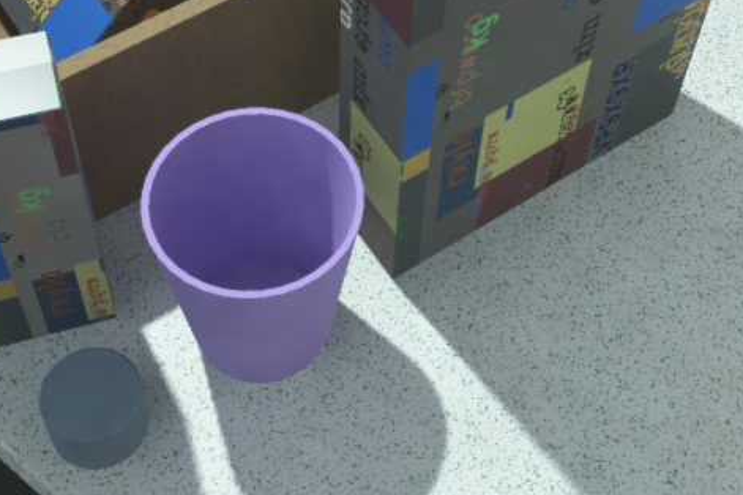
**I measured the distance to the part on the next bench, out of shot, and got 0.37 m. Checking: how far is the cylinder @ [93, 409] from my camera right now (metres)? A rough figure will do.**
0.62

